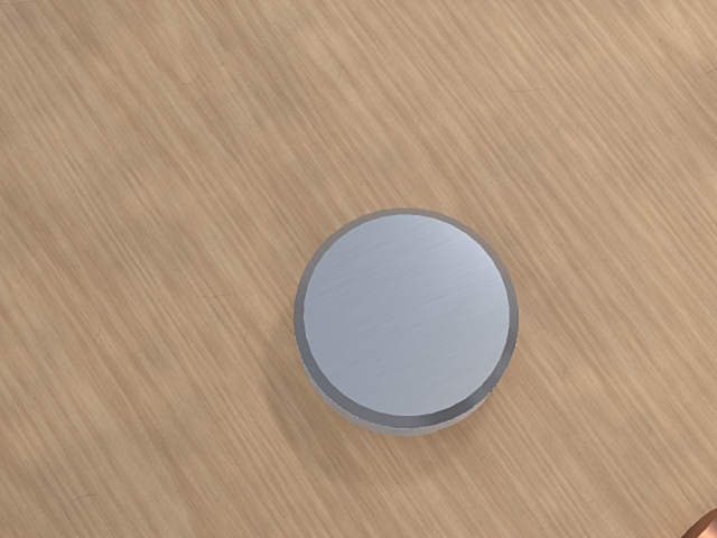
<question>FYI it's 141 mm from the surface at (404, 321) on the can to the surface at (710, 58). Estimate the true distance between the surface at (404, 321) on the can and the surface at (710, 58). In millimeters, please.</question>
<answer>141 mm</answer>
